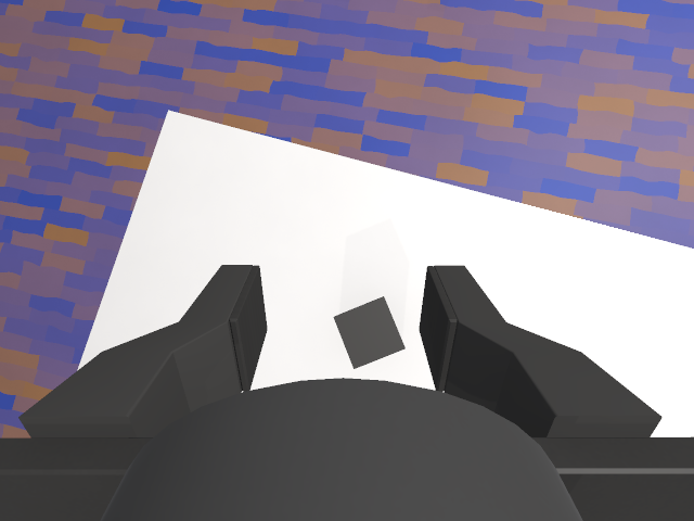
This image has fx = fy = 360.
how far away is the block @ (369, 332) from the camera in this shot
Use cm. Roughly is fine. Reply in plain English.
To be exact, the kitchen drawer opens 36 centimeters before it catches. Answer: Around 20 centimeters.
